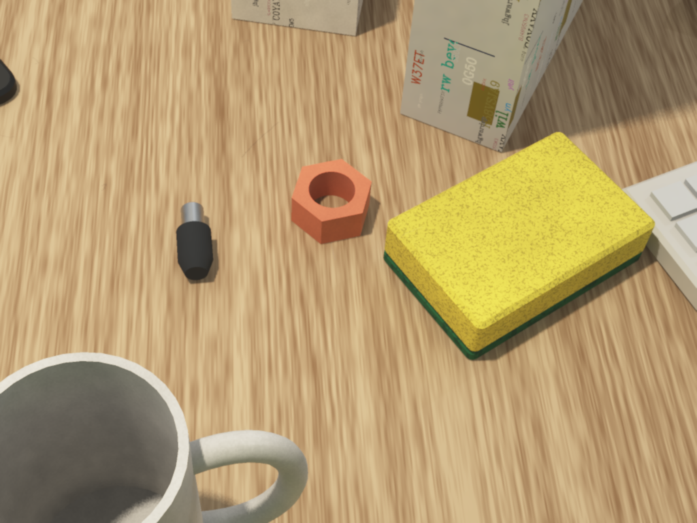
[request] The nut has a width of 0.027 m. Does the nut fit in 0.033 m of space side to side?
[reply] yep
